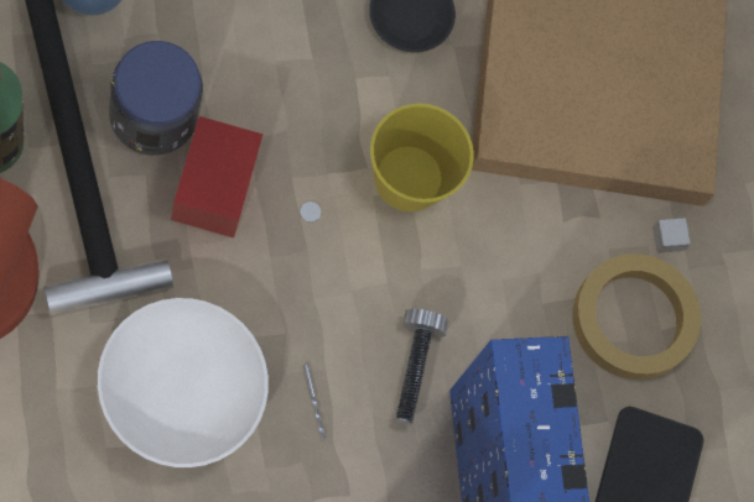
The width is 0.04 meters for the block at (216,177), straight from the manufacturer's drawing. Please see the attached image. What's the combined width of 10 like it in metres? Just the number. 0.4
